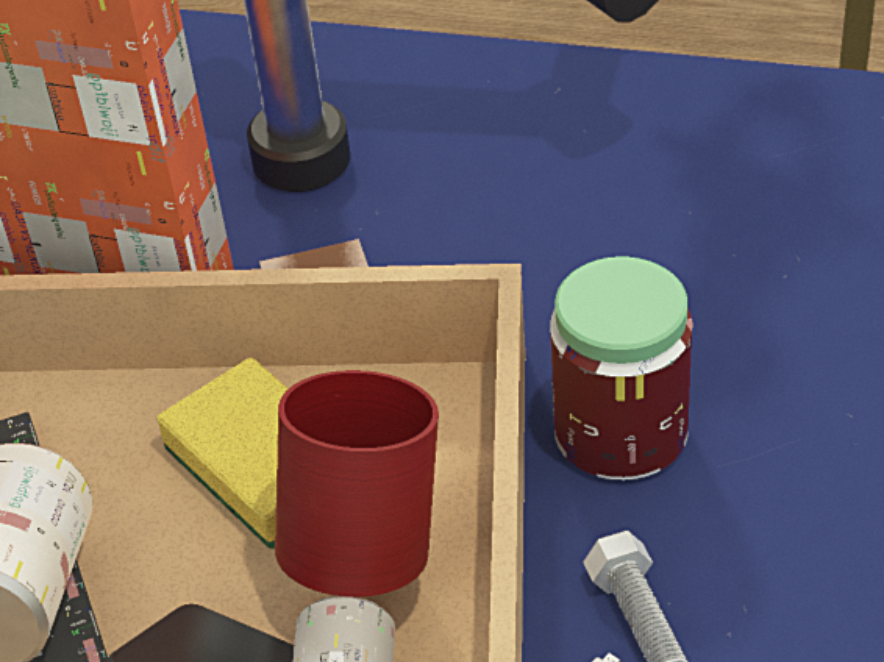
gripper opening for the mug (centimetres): 8.2
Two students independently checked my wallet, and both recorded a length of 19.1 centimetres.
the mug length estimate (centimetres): 12.2
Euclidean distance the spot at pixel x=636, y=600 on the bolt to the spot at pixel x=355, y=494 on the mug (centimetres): 17.1
